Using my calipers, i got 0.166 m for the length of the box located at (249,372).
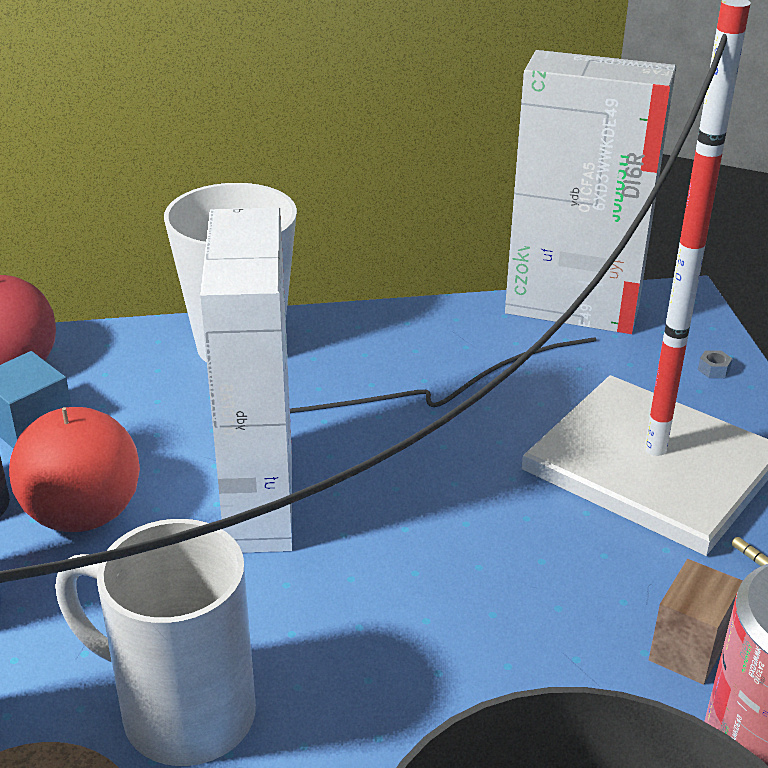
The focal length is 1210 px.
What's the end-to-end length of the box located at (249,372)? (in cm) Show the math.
Actual span ~ 16.6 cm (your figure)
So the length is 16.6 cm.
